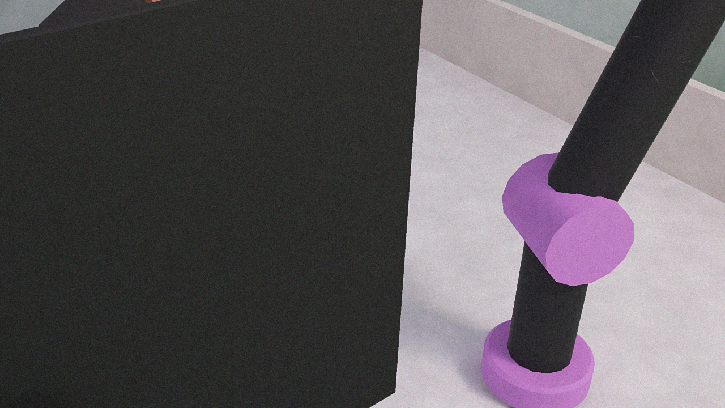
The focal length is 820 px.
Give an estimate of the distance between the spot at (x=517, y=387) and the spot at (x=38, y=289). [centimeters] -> 50 centimeters
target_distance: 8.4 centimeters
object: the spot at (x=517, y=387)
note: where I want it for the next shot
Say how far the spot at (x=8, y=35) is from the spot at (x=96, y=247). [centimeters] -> 11.1 centimeters
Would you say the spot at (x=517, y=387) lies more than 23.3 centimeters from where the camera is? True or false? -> True
